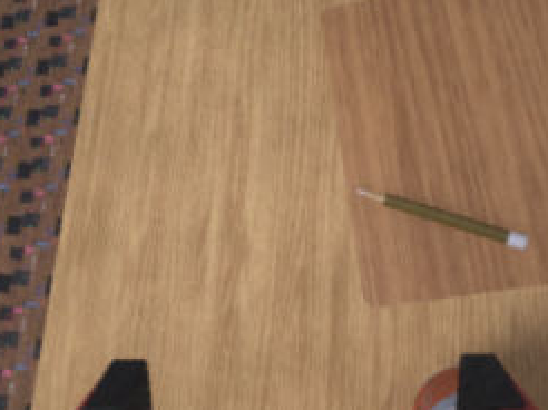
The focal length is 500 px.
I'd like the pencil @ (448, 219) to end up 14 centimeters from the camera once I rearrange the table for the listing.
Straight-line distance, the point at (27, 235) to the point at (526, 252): 149.1 centimeters.
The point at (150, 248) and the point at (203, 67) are 16.7 centimeters apart.
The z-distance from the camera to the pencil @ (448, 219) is 35.7 centimeters.
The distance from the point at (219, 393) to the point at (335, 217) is 16.2 centimeters.
